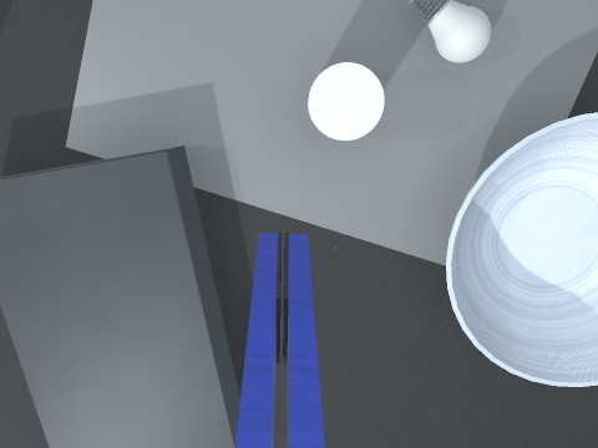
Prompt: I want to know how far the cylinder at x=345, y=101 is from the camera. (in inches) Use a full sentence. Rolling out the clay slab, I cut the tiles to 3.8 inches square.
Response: The cylinder at x=345, y=101 sits 9.1 inches from the camera.

